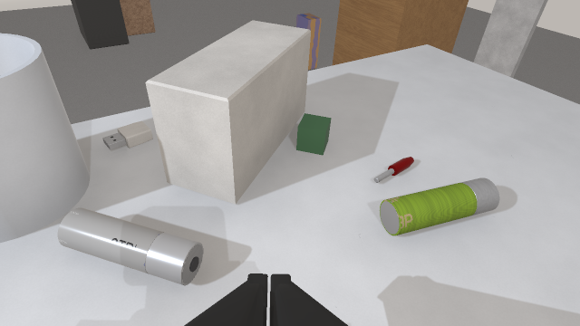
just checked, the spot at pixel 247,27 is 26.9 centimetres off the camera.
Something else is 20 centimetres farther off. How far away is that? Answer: 46.9 centimetres
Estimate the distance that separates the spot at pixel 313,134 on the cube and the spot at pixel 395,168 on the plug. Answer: 6.2 centimetres
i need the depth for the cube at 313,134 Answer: 25.9 centimetres
